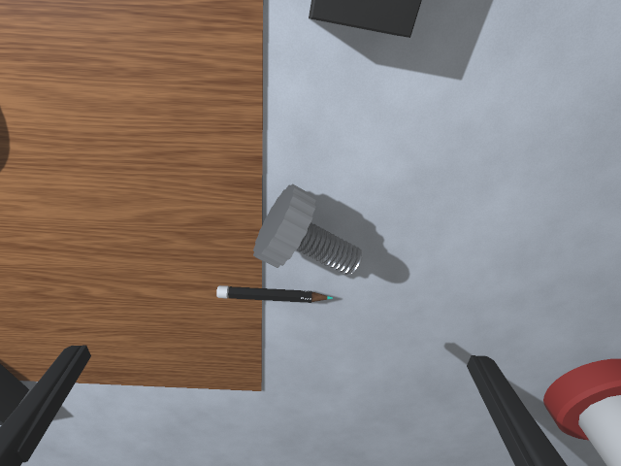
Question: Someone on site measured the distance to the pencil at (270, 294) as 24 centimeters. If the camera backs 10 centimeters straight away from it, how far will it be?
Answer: 34 centimeters

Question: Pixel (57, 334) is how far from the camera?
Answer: 26.4 centimeters

